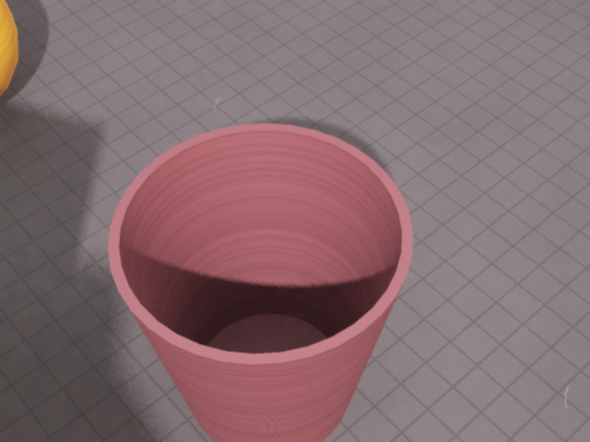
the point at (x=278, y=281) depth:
30.3 cm.
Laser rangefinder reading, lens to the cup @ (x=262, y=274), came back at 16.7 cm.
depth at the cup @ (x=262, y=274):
16.7 cm.
